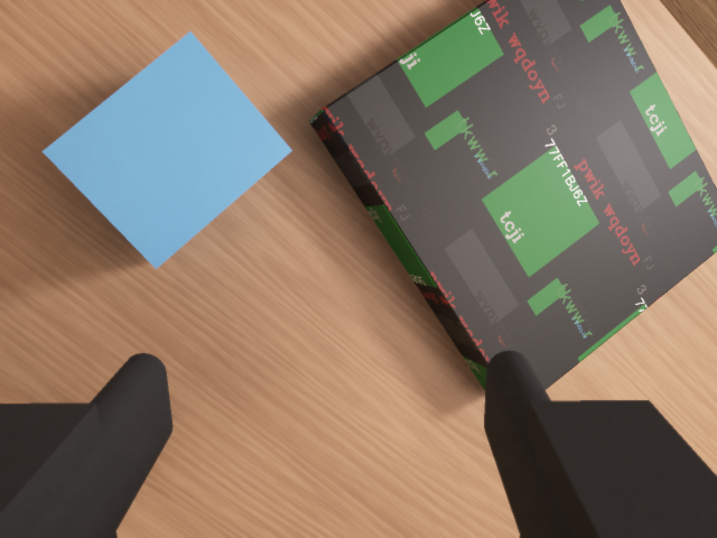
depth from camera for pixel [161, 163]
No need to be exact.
14 cm
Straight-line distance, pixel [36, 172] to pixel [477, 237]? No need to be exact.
14 cm
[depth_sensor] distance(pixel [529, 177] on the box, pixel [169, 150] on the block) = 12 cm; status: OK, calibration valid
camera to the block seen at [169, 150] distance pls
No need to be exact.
16 cm
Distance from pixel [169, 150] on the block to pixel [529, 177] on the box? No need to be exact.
12 cm
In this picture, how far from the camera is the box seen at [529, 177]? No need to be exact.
21 cm
